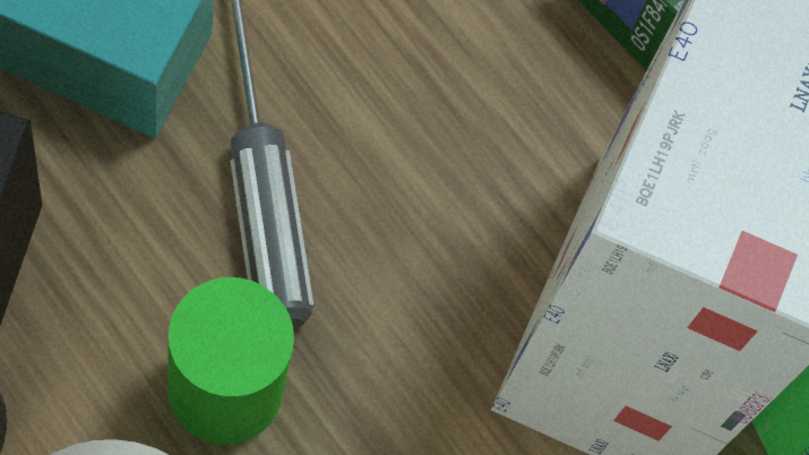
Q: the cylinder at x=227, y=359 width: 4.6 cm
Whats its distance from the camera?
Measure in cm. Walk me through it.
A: True size ≈ 4.6 cm (your figure)
Edges: (167, 358), (288, 363)
Apparent size = √((288 - 167)² + (363 - 358)²) = 121 px
Focal length ≈ 1980 px
Depth = focal length × true size / apparent size = 1980 × 4.6 / 121 = 75.3 cm
